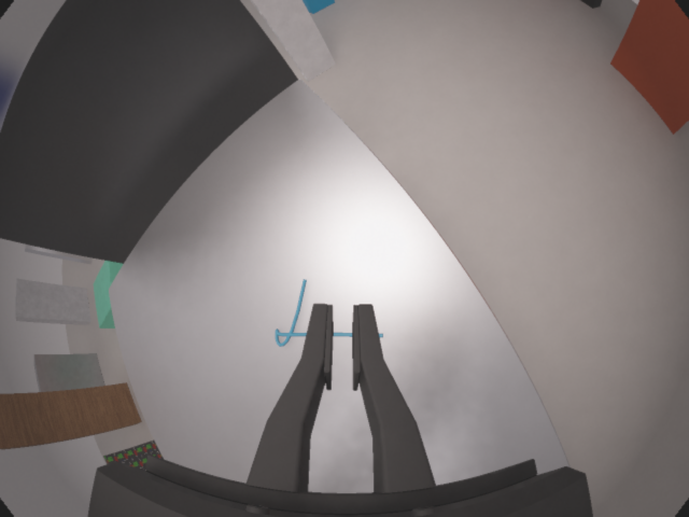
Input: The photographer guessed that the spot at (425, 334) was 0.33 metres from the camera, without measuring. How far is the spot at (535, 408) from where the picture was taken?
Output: 0.225 metres
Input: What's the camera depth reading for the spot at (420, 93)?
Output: 1.047 metres
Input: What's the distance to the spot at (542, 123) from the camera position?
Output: 0.84 metres
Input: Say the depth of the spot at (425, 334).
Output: 0.288 metres
